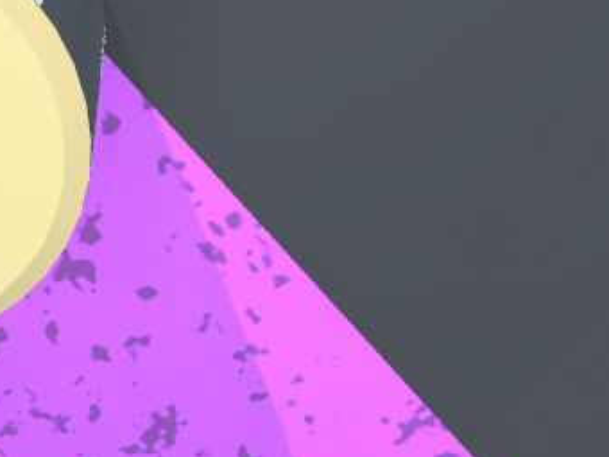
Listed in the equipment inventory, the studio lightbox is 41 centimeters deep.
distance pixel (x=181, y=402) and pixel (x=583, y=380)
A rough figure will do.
104 centimeters
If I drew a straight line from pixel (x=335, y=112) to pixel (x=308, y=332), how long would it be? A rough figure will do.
7 centimeters
